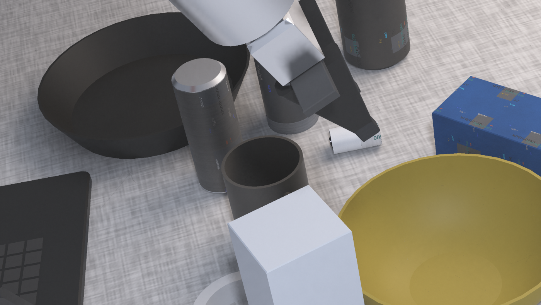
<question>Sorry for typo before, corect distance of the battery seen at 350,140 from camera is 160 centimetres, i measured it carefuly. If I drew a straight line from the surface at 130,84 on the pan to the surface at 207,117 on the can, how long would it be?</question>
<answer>Approximately 36.3 centimetres.</answer>
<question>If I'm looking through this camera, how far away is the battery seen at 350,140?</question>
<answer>160 centimetres.</answer>
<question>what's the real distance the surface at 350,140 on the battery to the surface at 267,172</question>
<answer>Approximately 15.6 centimetres.</answer>
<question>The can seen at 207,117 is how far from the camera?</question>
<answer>Approximately 151.1 centimetres.</answer>
